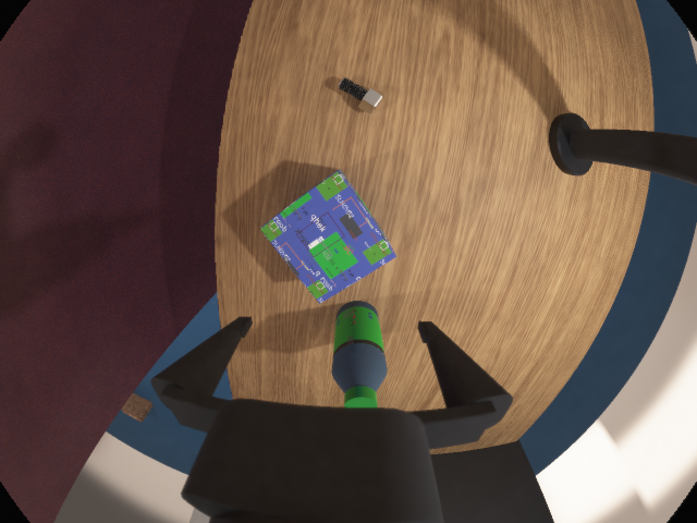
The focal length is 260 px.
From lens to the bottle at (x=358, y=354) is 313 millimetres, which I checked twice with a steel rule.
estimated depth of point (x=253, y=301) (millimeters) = 445
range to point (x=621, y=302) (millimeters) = 1758
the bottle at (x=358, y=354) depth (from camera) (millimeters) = 313
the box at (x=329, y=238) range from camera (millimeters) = 311
